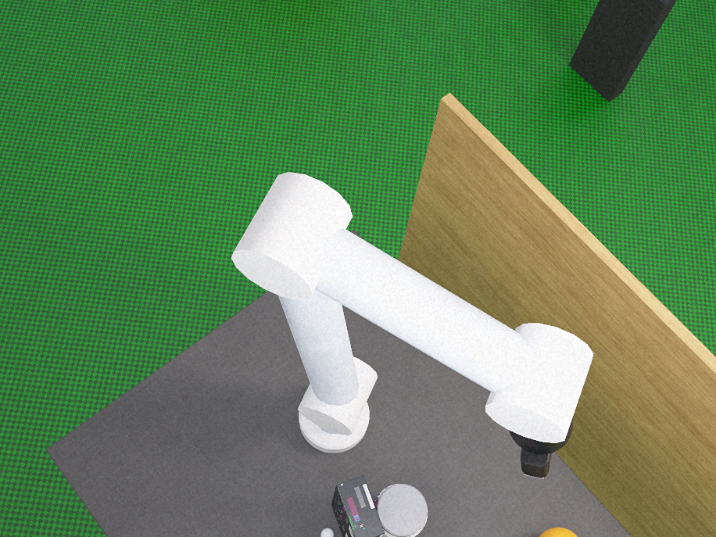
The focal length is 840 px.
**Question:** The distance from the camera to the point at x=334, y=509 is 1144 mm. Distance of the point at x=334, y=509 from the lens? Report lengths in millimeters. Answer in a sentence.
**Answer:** Measured from the camera, the point at x=334, y=509 is 1144 millimeters away.

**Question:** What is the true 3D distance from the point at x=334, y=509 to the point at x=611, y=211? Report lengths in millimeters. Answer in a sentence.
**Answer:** Taking depth into account, the point at x=334, y=509 and the point at x=611, y=211 are 1425 millimeters apart.

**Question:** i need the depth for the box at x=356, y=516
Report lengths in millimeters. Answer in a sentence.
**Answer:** The box at x=356, y=516 is at a depth of 1020 millimeters.

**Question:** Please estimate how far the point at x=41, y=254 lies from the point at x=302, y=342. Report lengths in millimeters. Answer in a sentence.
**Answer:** The 3D distance between the point at x=41, y=254 and the point at x=302, y=342 comes to 1423 millimeters.

